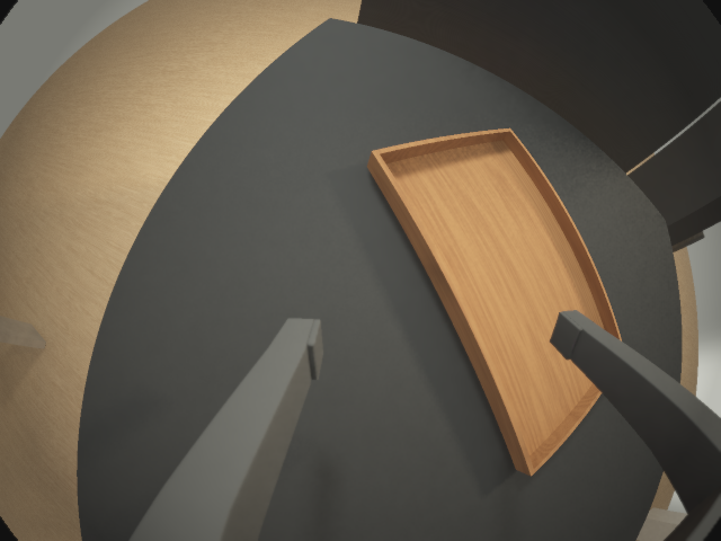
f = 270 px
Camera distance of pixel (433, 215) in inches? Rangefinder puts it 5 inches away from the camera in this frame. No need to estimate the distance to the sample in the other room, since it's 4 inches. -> 5
